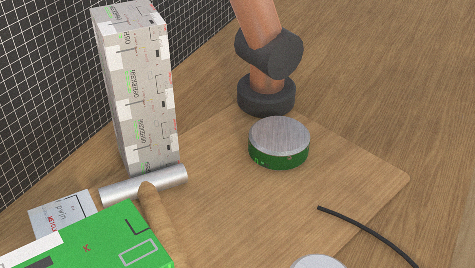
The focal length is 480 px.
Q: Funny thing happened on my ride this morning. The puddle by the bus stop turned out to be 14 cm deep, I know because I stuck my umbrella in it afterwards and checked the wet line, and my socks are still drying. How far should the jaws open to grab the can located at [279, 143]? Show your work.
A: Depth ≈ 65.0 cm
Edges: (248, 140), (309, 145)
Size in pixels = √((309 - 248)² + (145 - 140)²) = 61 px
Actual size = depth · size in pixels / focal length = 65.0 · 61 / 480 = 8.3 cm
